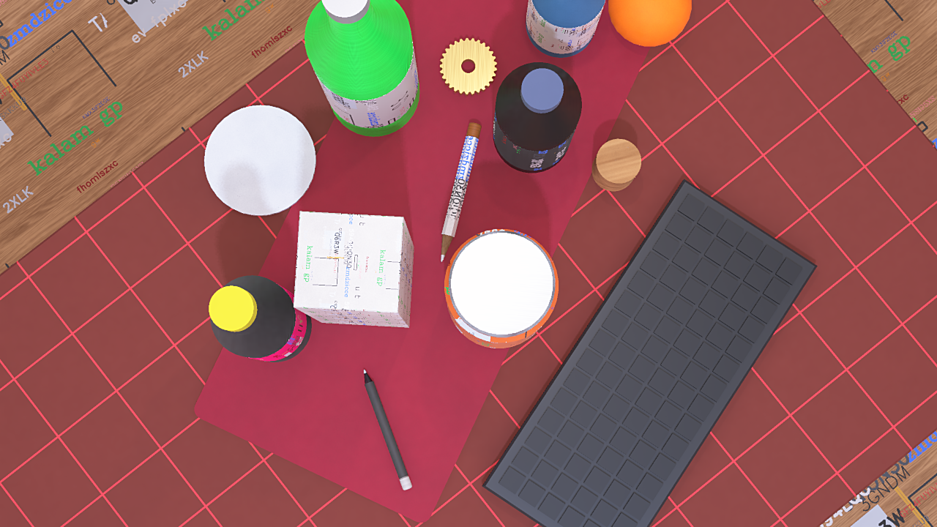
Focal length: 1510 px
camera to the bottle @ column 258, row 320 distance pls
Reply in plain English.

Relative to the camera, the bottle @ column 258, row 320 sits at a depth of 104.2 centimetres.

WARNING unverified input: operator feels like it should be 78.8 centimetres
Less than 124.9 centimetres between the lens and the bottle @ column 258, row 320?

yes

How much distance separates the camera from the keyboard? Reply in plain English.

The camera sees the keyboard at a depth of 122 centimetres.

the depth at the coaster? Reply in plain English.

Measured from the camera, the coaster is 124.7 centimetres away.

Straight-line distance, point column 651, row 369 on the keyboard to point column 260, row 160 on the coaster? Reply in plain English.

Straight-line distance, point column 651, row 369 on the keyboard to point column 260, row 160 on the coaster: 36.5 centimetres.

